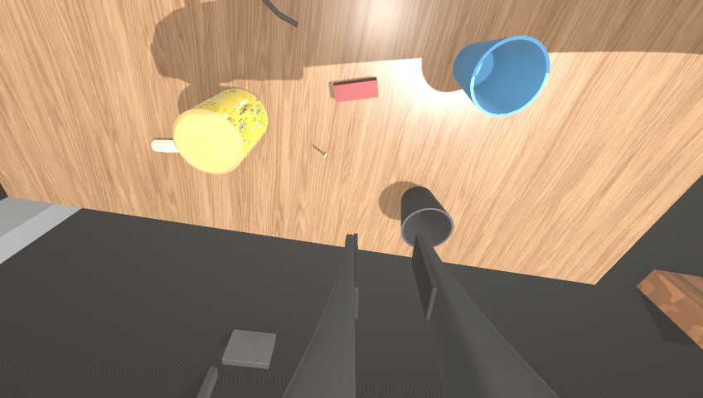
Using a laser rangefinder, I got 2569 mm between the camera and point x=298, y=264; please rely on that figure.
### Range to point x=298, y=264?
The answer is 2569 mm.

